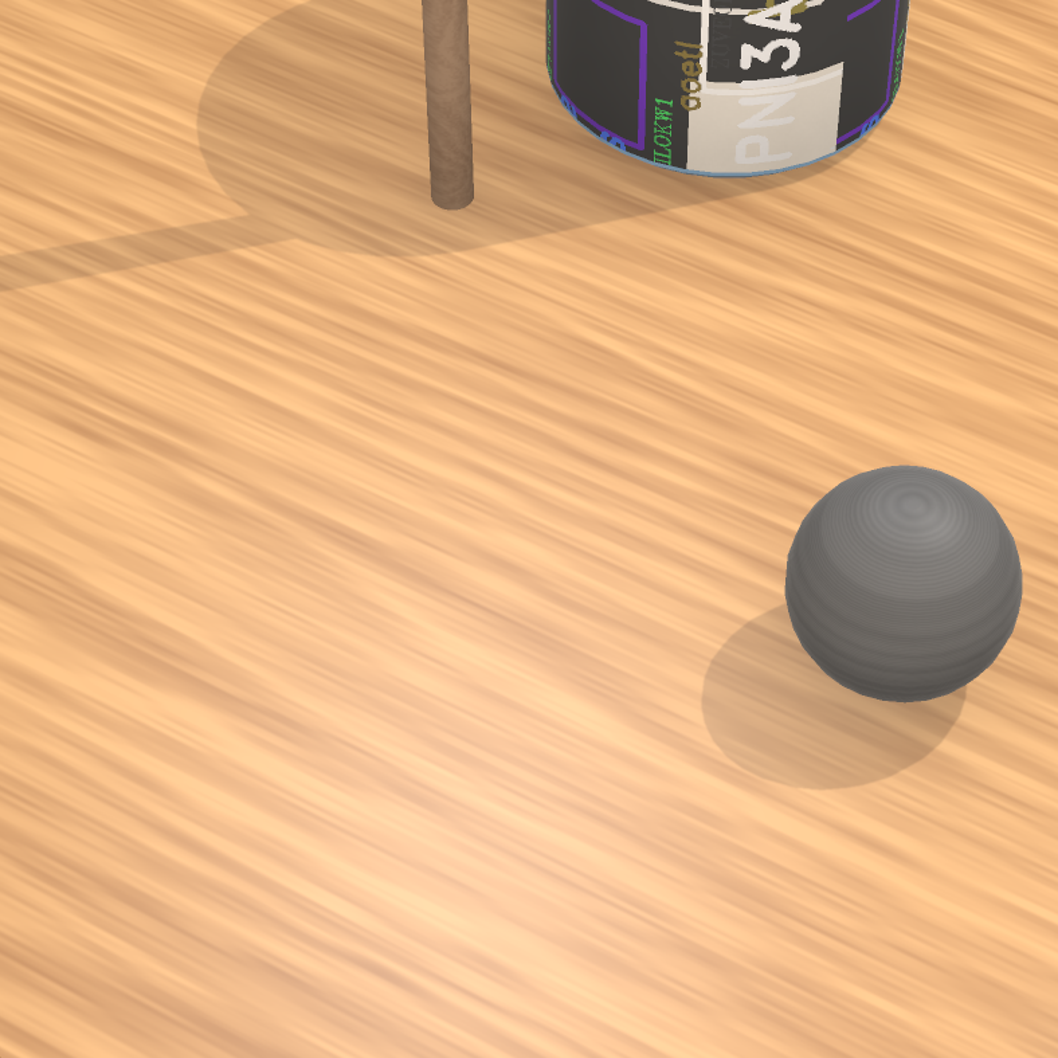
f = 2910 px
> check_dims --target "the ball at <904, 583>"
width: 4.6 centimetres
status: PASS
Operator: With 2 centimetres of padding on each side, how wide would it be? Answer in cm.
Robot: 8.6 centimetres
